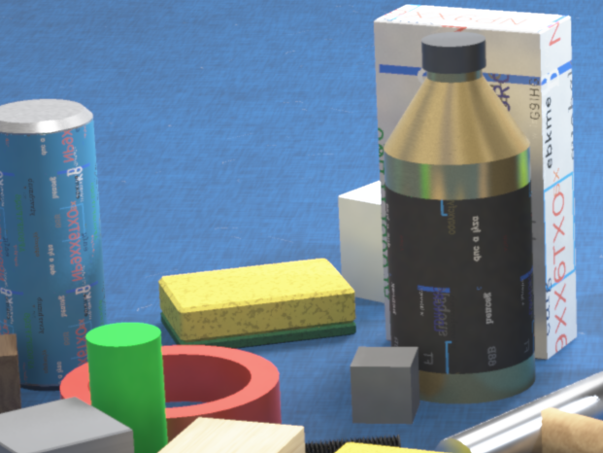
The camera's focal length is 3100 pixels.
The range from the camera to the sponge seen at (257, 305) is 1.55 m.
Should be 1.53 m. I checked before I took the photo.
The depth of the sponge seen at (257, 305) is 1.53 m.
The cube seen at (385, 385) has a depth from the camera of 1.42 m.
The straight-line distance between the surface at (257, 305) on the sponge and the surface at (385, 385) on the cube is 0.13 m.
